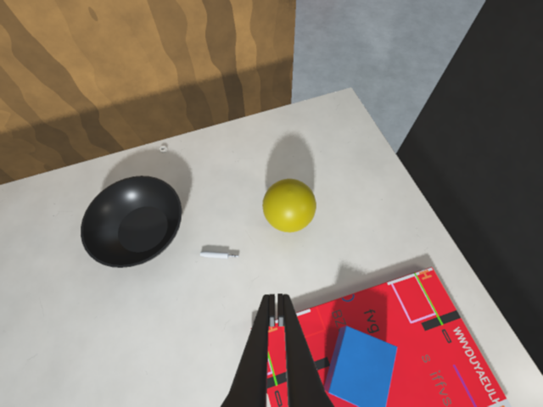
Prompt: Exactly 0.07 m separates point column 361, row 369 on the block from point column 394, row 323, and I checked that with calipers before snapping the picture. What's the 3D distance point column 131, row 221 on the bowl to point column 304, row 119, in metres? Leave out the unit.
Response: 0.28

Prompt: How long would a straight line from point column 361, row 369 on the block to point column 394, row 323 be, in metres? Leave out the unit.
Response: 0.07

